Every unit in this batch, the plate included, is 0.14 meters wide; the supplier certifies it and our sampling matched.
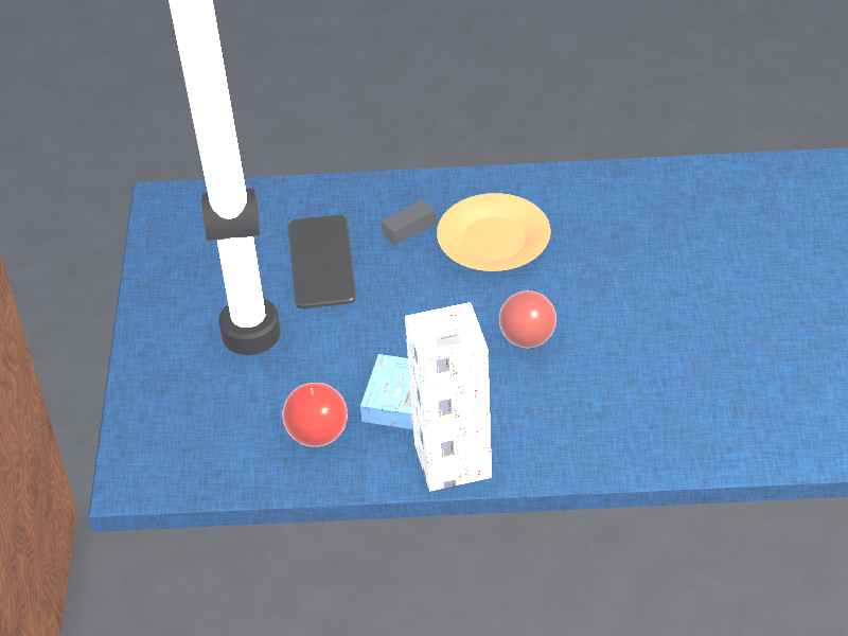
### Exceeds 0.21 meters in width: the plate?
nope

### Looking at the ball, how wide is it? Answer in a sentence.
In reality, the ball is 0.07 meters wide.

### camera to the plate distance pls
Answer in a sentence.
In camera coordinates, the plate has a depth of 2.25 meters.

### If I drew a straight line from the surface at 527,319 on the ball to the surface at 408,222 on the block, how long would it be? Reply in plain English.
Straight-line distance, the surface at 527,319 on the ball to the surface at 408,222 on the block: 0.25 meters.

